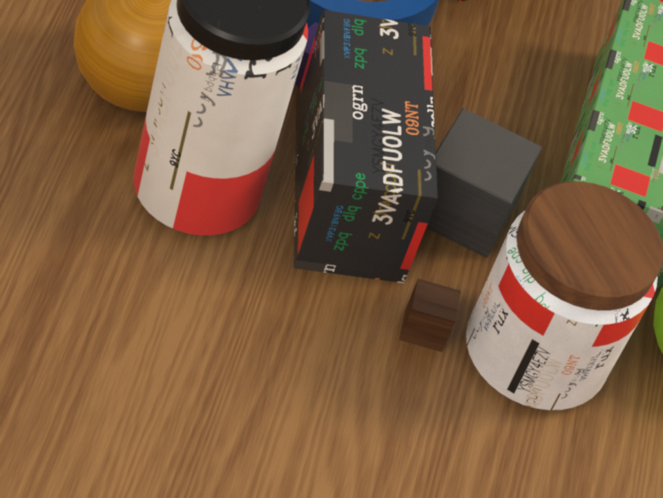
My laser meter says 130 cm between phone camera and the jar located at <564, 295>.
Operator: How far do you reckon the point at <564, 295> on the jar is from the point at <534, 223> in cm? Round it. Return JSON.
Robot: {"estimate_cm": 5}
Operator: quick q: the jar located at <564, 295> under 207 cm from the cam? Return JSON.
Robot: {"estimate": true}
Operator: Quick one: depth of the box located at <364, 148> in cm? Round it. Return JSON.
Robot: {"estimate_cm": 138}
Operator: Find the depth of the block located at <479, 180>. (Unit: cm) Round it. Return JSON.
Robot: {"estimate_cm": 143}
